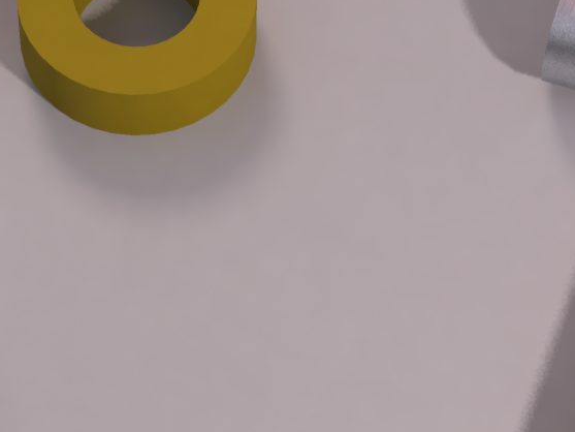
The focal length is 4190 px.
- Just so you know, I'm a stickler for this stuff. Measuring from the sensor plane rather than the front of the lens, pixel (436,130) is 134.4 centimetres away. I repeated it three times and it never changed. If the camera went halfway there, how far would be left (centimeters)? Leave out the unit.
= 67.2
